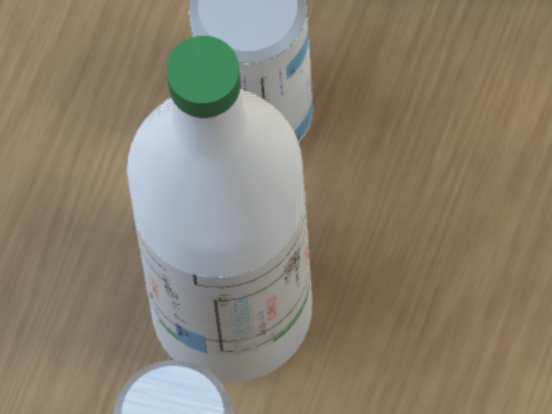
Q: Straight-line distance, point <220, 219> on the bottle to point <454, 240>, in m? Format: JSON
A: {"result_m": 0.24}
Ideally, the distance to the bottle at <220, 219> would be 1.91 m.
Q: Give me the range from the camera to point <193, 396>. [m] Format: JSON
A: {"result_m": 2.04}
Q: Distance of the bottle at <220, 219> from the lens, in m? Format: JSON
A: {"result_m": 1.99}
